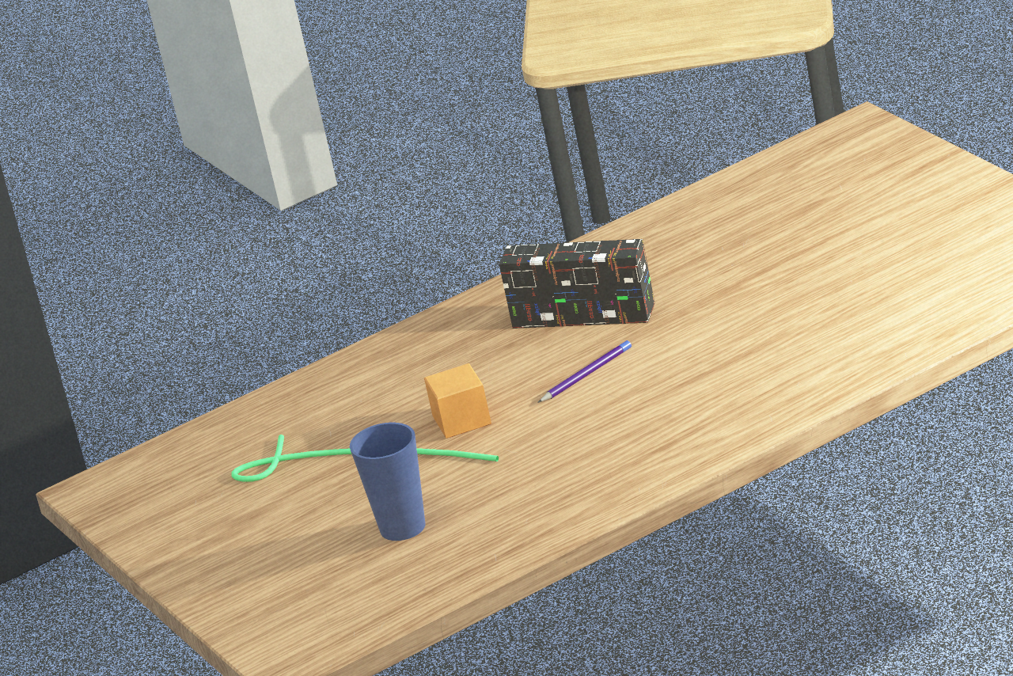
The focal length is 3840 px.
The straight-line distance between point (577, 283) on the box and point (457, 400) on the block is 0.24 meters.
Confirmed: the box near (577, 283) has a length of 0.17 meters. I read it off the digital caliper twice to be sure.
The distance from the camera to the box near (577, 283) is 4.43 meters.
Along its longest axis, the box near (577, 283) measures 0.17 meters.
